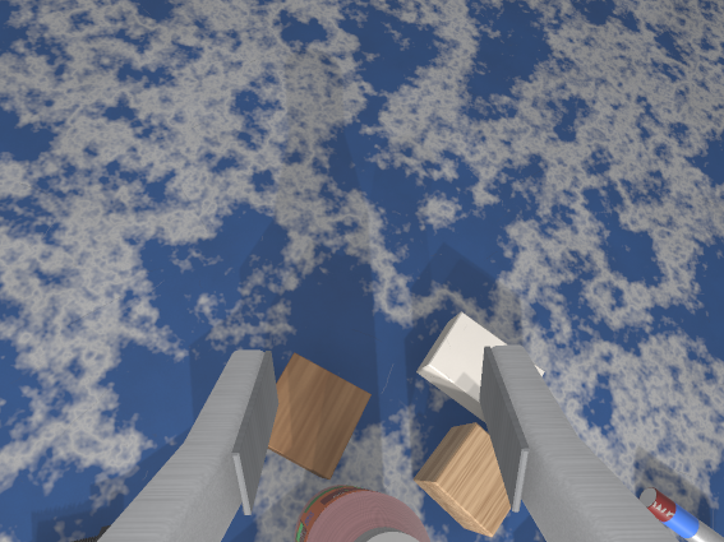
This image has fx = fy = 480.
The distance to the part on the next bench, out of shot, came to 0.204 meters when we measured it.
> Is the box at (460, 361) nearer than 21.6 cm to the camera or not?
no
